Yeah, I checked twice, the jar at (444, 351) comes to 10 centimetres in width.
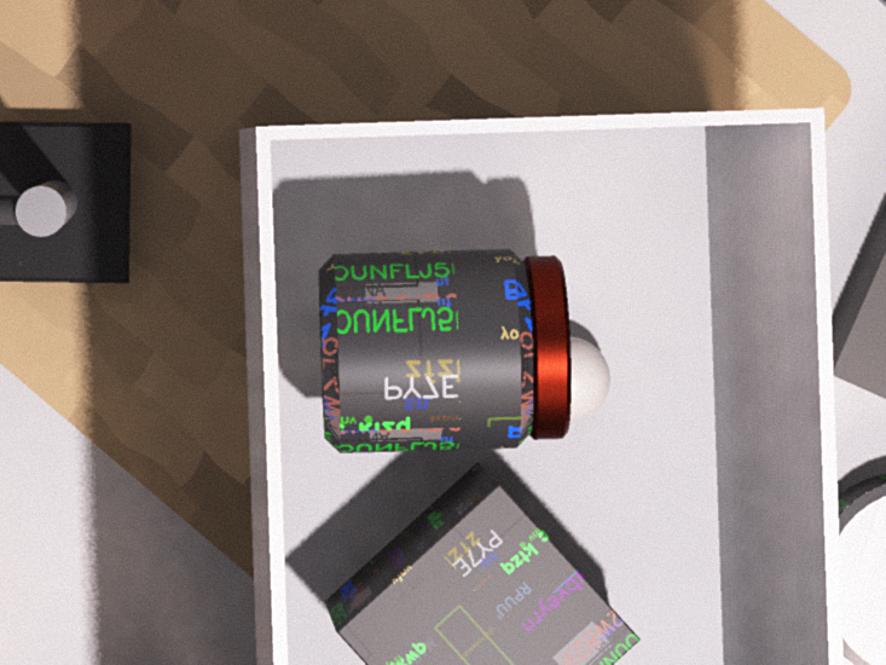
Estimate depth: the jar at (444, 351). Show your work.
Physical span = 10.0 cm (from the question)
Edge pixels: (320, 354), (569, 346)
Span in pixels = sqrt((569 - 320)^2 + (354 - 346)^2) = 249 px
Focal length: about 3220 px
Distance from the camera = focal length * physical span / span in pixels = 3220 * 10.0 / 249 = 129.3 cm
